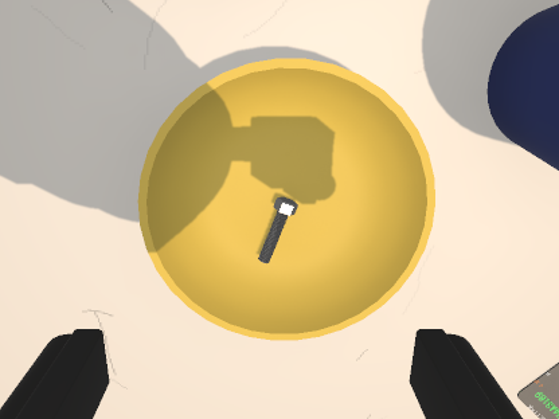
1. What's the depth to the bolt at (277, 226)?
17.6 centimetres.
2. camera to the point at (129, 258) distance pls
18.8 centimetres.
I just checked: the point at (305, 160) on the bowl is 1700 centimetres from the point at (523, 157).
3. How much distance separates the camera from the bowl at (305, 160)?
17.4 centimetres.
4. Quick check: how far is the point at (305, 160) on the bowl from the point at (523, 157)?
I think there's been a mix-up: it looks like 8.8 centimetres, not 1700 centimetres.
